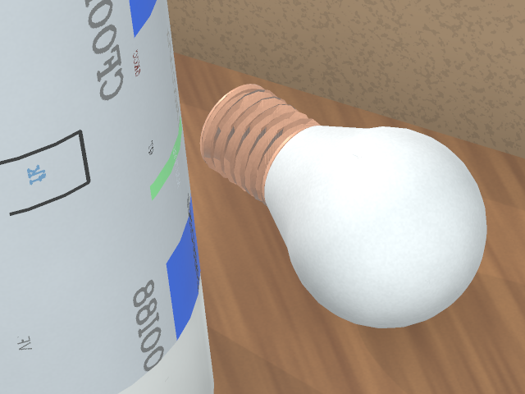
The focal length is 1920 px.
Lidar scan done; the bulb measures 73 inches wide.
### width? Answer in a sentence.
It looks closer to 1.7 inches, so I'd double-check that 73 inches.

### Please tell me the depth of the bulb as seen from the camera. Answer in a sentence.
That's 17.9 inches.

